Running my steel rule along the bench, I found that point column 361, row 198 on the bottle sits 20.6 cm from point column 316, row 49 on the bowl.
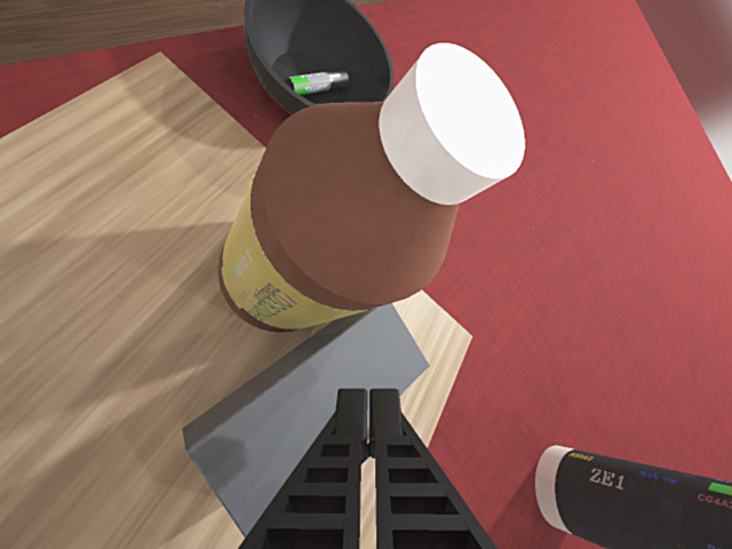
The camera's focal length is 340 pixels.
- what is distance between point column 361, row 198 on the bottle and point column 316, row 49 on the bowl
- 20.6 cm
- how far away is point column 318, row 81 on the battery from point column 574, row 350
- 30.7 cm
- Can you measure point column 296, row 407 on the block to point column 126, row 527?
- 8.4 cm
